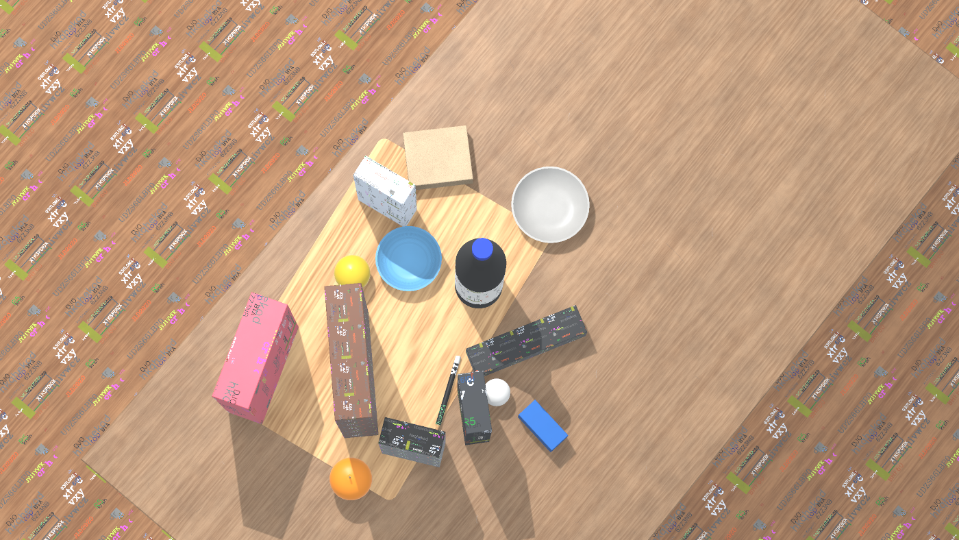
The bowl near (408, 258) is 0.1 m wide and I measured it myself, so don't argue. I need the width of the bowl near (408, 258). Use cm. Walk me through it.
True size: about 10.0 cm (from the question)
No estimate is needed, so the answer is 10.0 cm.
